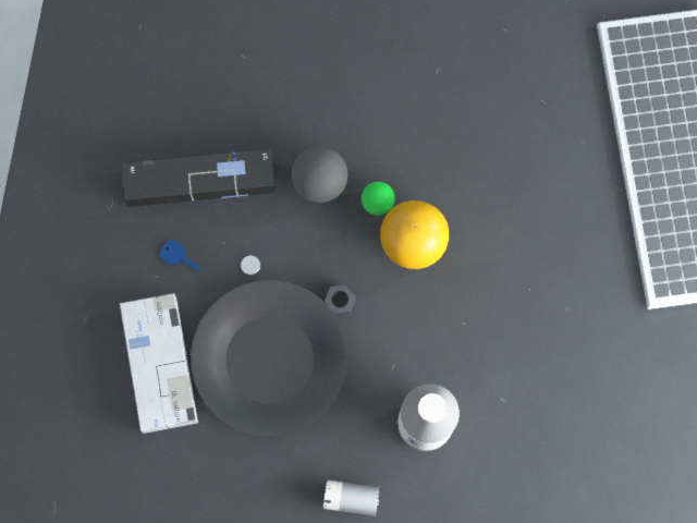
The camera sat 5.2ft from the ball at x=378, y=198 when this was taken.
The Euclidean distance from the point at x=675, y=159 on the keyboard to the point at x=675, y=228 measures 0.2ft.
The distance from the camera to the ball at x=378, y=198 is 5.2ft.
